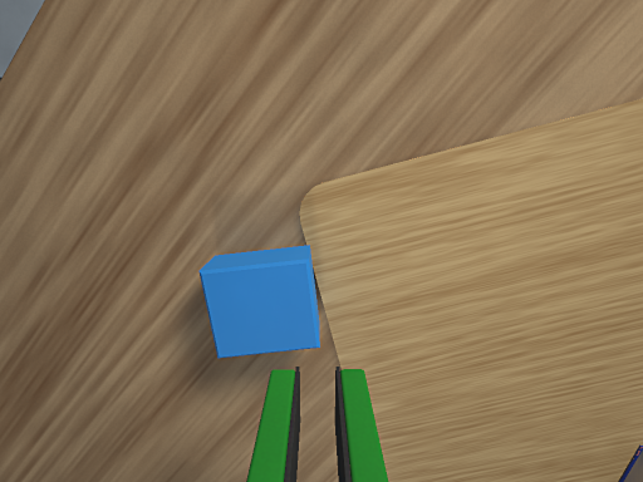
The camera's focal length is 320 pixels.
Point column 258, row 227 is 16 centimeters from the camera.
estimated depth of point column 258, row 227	16 centimeters
